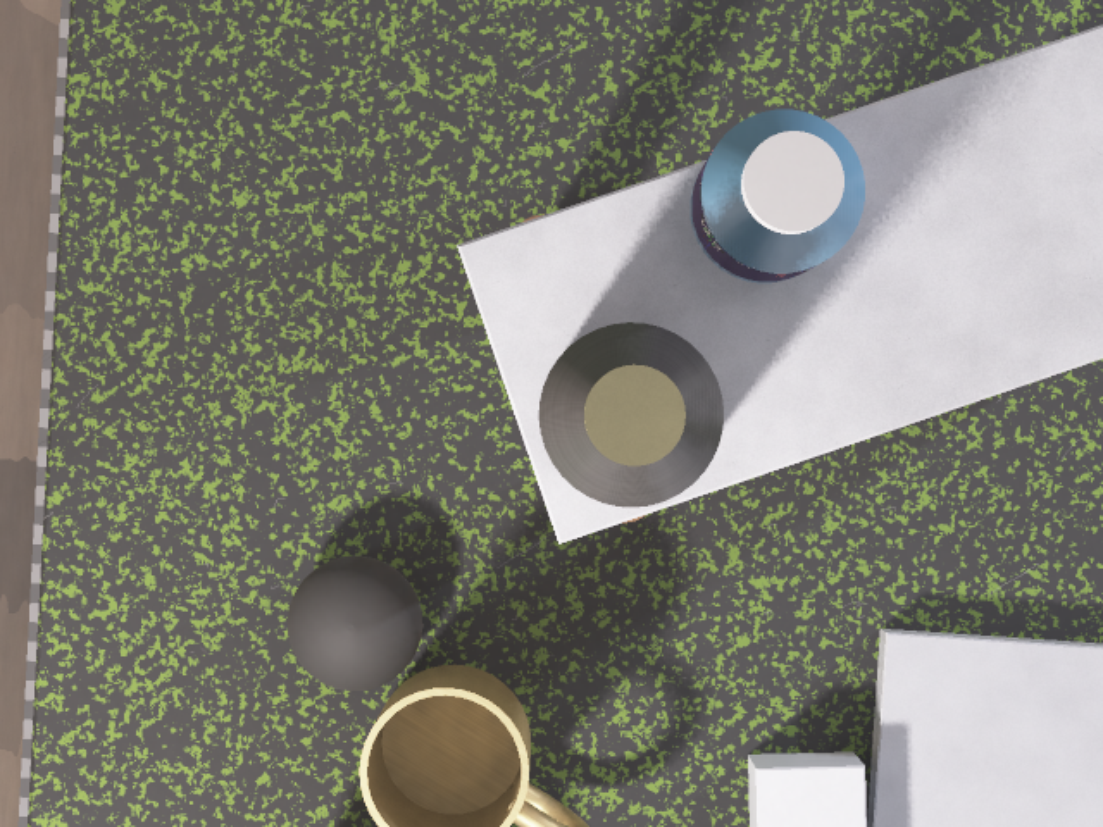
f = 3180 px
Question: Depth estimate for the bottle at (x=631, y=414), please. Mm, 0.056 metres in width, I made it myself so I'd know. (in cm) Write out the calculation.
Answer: Actual size ~ 5.6 cm (your figure)
Opposite edges: (540, 415), (722, 415)
Size in the image = 722 - 540 = 182 px
Distance from the camera = focal length * actual size / size in the image = 3180 * 5.6 / 182 = 97.8 cm
